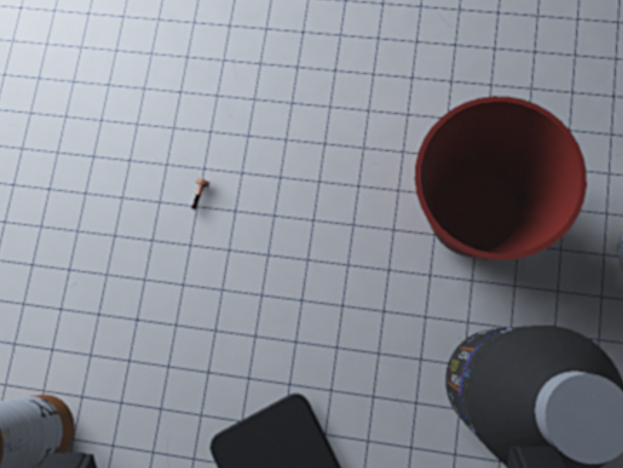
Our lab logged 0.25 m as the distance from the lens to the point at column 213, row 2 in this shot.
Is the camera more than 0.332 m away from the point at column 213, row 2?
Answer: No
